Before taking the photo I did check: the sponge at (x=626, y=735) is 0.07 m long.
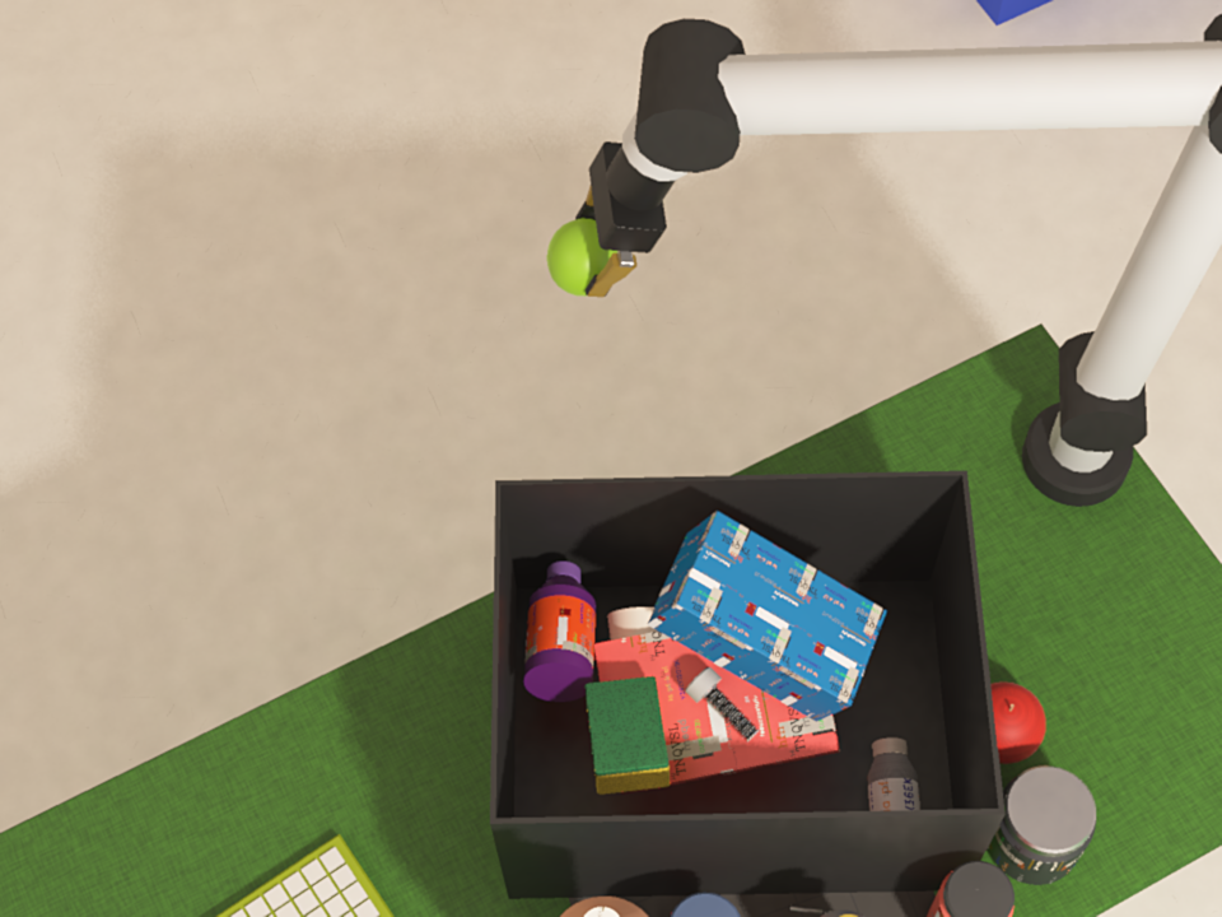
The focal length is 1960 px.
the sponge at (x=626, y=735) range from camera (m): 1.19
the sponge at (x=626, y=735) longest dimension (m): 0.07
